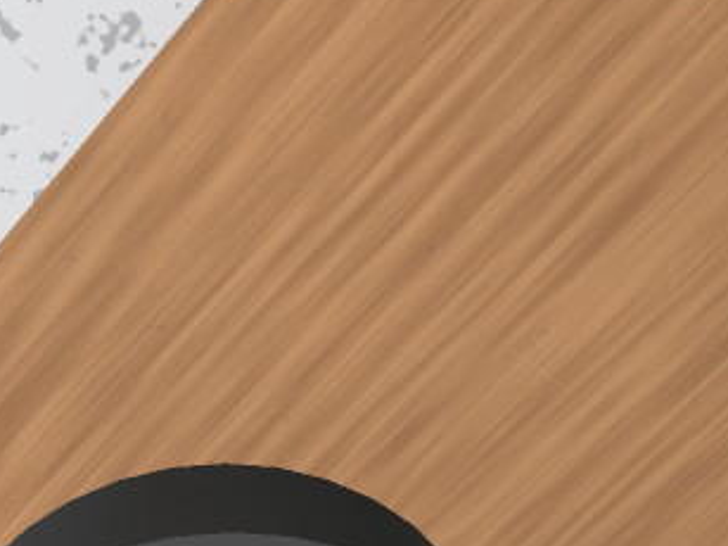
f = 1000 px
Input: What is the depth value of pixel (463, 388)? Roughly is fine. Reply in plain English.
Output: Close to 18 centimeters.
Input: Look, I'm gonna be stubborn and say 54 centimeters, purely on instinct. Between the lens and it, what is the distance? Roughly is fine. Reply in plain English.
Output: It's about 18 centimeters away.
